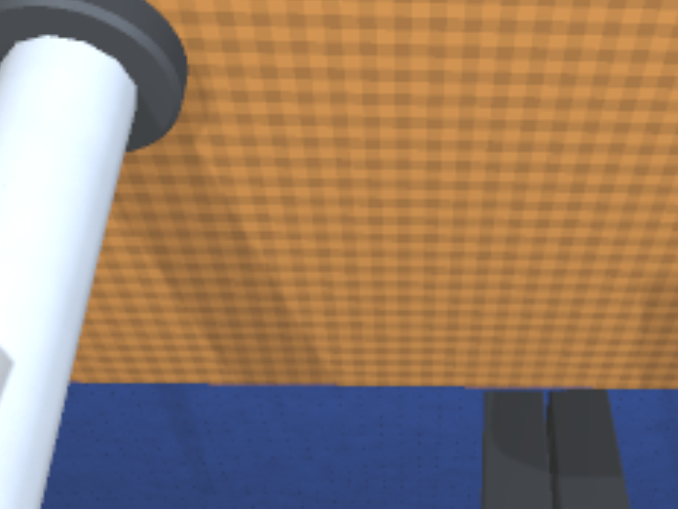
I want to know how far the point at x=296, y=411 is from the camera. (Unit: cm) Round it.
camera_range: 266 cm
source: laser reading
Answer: 266 cm
